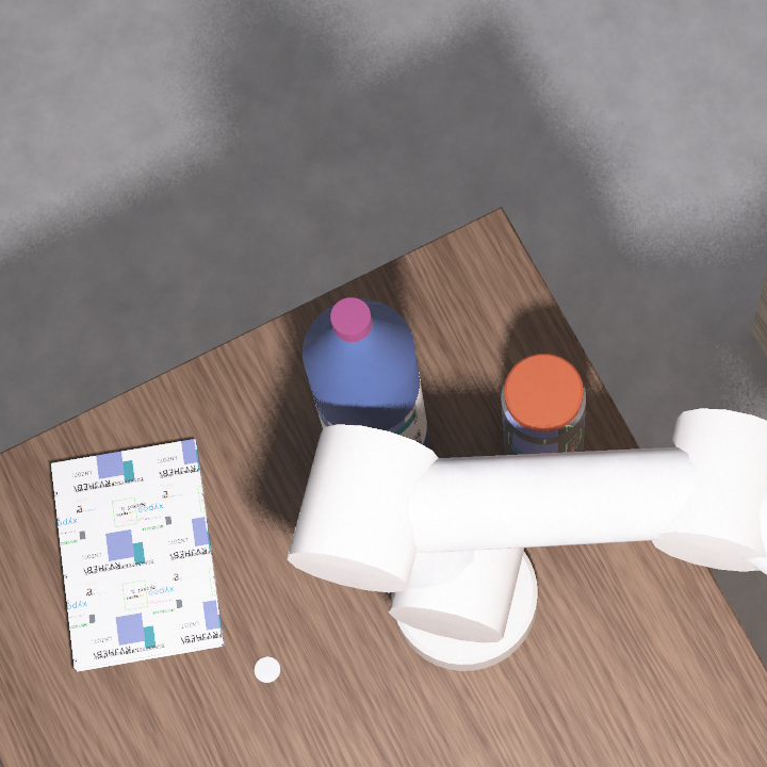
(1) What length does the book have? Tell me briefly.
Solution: Around 0.6 ft, longest side.
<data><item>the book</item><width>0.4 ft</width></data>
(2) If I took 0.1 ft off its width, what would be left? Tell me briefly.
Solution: Going by the figure you gave, it's 0.3 ft.
